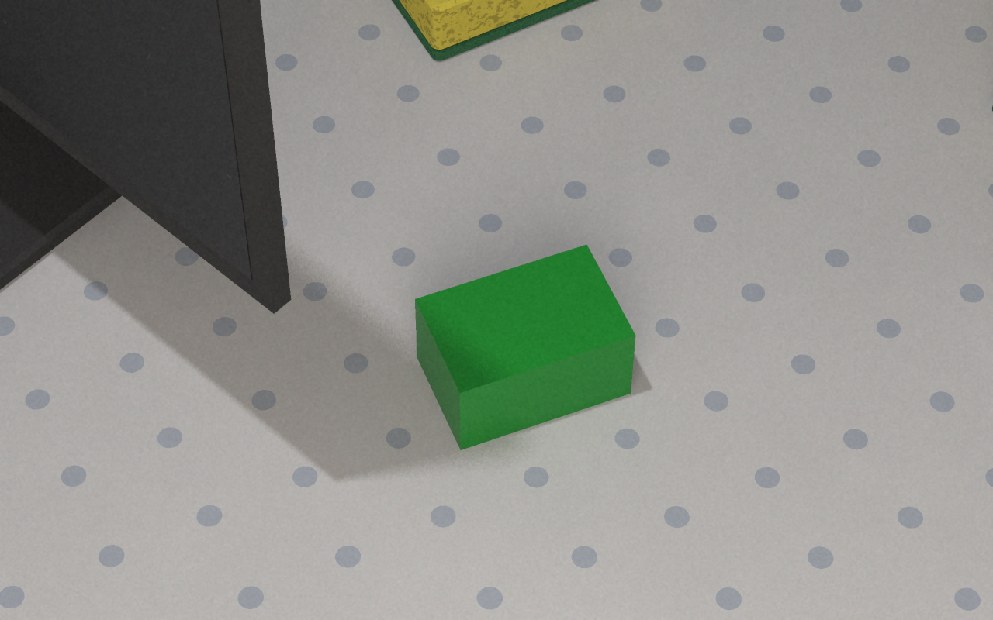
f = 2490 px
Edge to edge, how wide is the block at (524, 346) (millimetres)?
~78mm
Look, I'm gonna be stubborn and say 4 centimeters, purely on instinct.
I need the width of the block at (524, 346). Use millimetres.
~78mm
